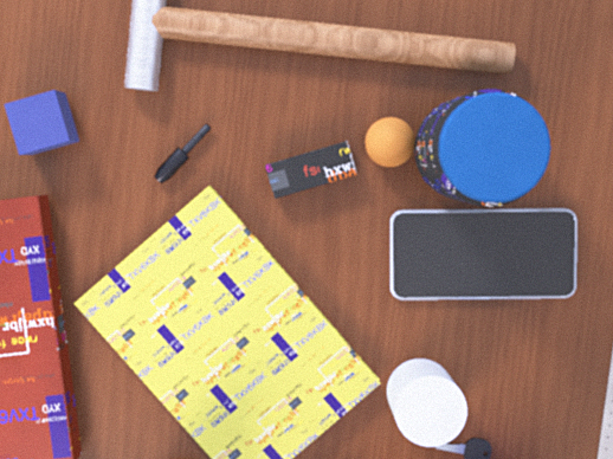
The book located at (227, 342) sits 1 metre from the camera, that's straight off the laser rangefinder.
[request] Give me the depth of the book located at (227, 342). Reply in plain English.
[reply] Along the camera's viewing axis, the book located at (227, 342) is 1 metre out.
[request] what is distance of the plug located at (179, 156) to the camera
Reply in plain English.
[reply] The z-distance from the camera to the plug located at (179, 156) is 0.991 metres.
